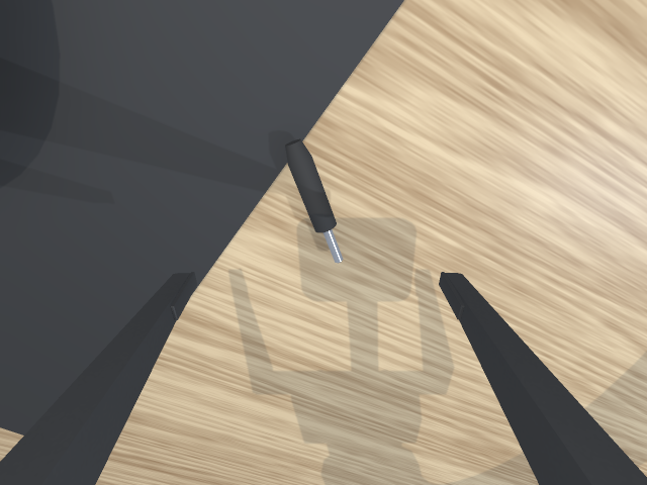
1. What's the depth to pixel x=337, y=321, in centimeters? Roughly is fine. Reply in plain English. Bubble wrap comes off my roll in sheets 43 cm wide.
Pixel x=337, y=321 has a depth from the camera of 17 cm.
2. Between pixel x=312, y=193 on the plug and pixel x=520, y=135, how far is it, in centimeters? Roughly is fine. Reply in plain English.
Between pixel x=312, y=193 on the plug and pixel x=520, y=135, the distance is 8 cm.
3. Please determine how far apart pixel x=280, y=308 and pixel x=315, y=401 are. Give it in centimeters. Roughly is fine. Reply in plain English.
Pixel x=280, y=308 and pixel x=315, y=401 are 8 cm apart.
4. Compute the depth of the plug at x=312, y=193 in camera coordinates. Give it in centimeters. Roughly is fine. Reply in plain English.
Along the camera's viewing axis, the plug at x=312, y=193 is 12 cm out.
